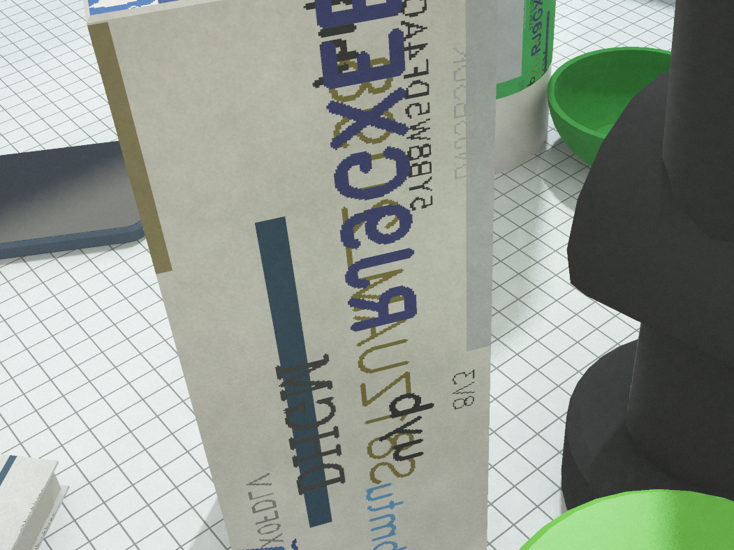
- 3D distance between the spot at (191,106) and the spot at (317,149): 1 inch
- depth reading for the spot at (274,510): 10 inches
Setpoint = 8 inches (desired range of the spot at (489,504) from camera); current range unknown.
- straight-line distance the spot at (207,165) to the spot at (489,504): 7 inches
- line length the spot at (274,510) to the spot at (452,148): 4 inches
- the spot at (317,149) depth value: 7 inches
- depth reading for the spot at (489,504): 13 inches
